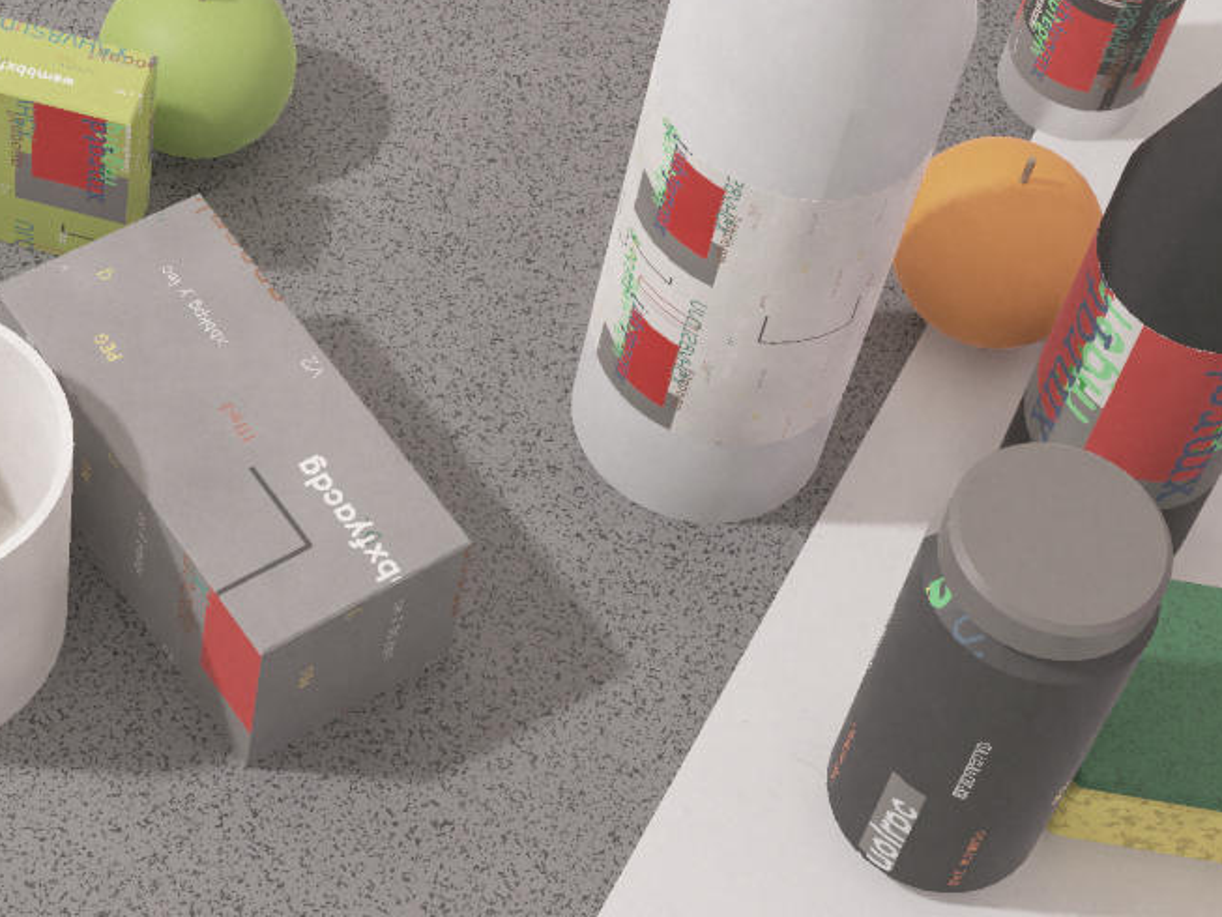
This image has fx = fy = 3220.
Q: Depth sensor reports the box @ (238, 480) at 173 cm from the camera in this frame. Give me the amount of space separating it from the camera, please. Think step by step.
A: Distance from the camera ≈ 173.0 cm (from the question)
There's nothing to calculate: the depth is 173.0 cm.
